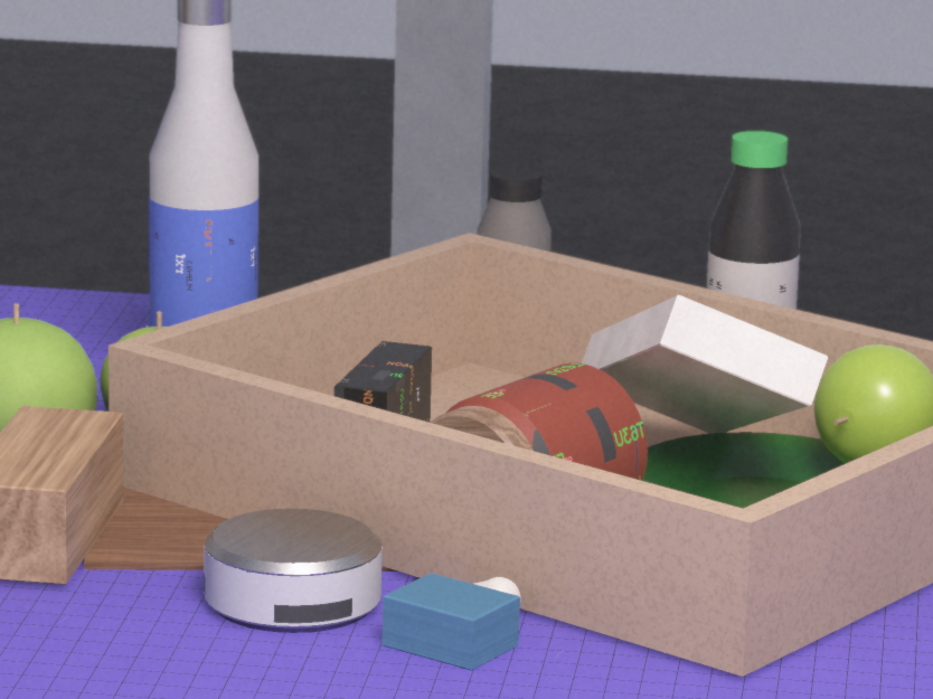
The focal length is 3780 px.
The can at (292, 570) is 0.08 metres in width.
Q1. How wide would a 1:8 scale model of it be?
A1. 0.01 metres.

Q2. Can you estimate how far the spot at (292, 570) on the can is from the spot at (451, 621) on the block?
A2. ~0.08 metres.

